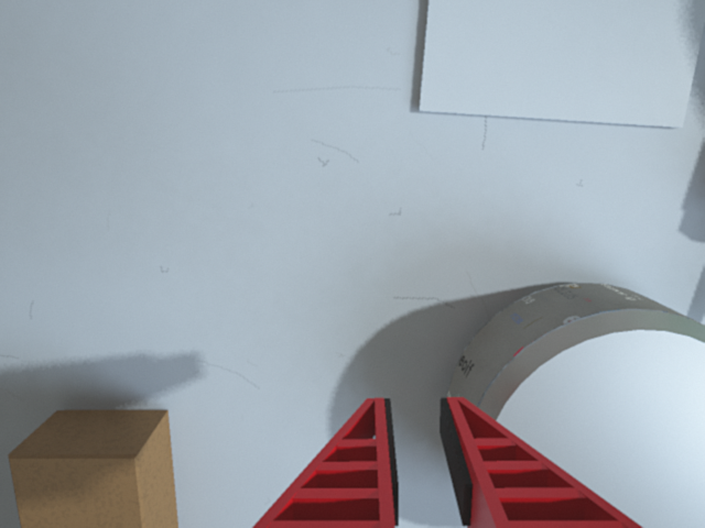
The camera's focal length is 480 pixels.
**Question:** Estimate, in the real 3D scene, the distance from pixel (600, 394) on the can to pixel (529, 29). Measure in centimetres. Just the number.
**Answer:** 10.3

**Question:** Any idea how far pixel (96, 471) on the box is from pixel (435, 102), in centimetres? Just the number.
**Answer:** 14.6

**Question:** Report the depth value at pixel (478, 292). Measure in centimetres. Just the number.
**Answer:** 15.6

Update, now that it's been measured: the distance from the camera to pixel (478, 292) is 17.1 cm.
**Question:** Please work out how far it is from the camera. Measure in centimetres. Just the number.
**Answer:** 17.1

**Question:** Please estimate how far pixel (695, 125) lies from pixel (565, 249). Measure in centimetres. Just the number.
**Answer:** 5.7

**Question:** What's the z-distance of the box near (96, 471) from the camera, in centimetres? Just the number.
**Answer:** 15.2

